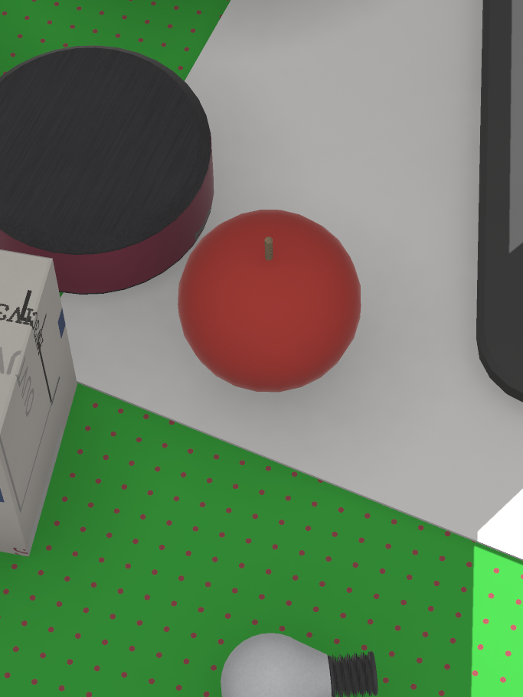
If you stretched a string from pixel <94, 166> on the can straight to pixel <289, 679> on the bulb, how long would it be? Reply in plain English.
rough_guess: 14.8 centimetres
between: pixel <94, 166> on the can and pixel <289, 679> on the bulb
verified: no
Somewhere around 18.8 centimetres.

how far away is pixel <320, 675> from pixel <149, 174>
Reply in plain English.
Close to 17.9 centimetres.

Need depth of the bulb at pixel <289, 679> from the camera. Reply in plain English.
That's 59.1 centimetres.

